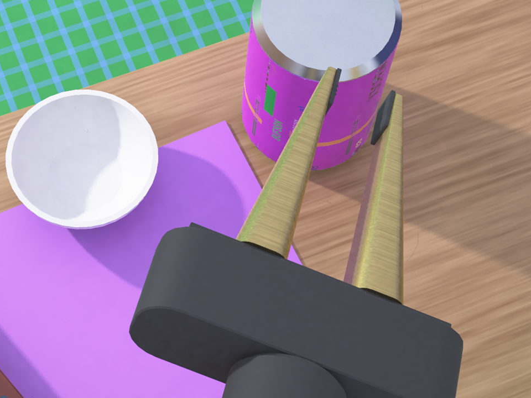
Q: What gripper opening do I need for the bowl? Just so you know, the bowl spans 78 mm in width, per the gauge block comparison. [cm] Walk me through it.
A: Physical size = 7.8 cm (your figure)
No estimate is needed, so the answer is 7.8 cm.
